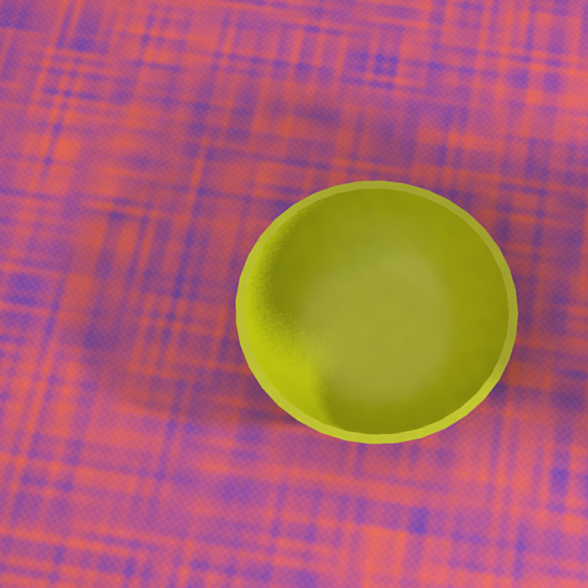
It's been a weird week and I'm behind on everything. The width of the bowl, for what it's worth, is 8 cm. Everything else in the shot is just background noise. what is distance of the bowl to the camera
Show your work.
Physical size = 8.0 cm, as given
Opposite edges: (236, 312), (517, 312)
Size in the image = 517 - 236 = 281 px
Focal length ~ 1150 px
Distance = focal length * physical size / size in the image = 1150 * 8.0 / 281 = 32.7 cm
